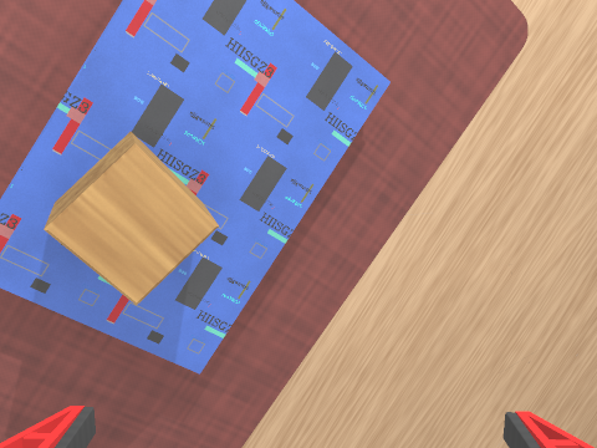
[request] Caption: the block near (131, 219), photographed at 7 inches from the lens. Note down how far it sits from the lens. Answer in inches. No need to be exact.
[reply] 7 inches
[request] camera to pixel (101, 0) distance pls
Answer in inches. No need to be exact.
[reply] roughly 8 inches
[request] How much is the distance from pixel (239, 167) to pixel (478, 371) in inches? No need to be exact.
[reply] roughly 8 inches
